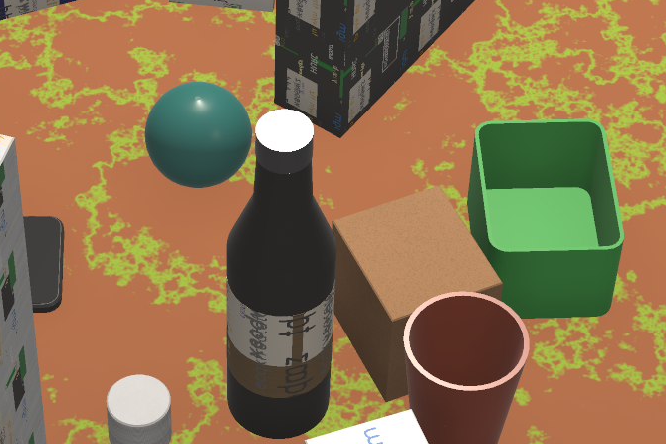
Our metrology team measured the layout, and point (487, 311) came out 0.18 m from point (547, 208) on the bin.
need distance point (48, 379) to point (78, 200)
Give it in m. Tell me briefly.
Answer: The vector from point (48, 379) to point (78, 200) has a length of 0.14 m.
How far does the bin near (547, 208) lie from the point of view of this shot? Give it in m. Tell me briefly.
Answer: Measured from the camera, the bin near (547, 208) is 1.52 m away.
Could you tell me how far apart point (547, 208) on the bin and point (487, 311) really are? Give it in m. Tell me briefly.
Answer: The Euclidean distance from point (547, 208) on the bin to point (487, 311) measures 0.18 m.
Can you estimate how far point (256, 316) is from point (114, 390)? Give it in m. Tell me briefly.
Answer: The vector from point (114, 390) to point (256, 316) has a length of 0.11 m.
